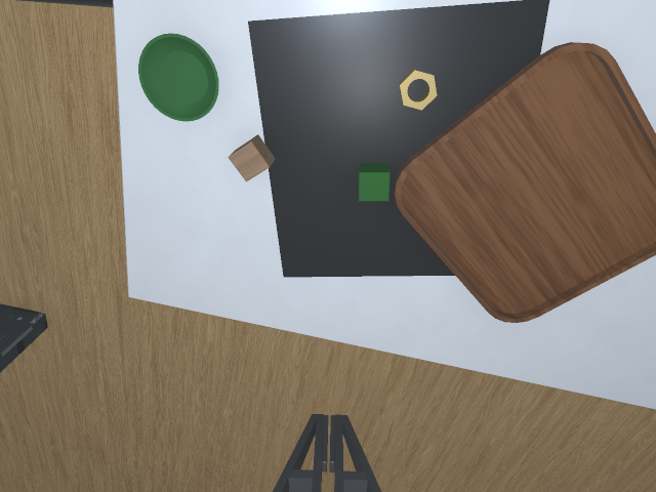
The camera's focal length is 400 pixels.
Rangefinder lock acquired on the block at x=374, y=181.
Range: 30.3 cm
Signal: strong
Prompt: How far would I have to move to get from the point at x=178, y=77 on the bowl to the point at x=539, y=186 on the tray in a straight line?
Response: 29.1 cm

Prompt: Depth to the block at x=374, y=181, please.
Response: 30.3 cm

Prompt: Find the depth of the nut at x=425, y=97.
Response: 28.3 cm

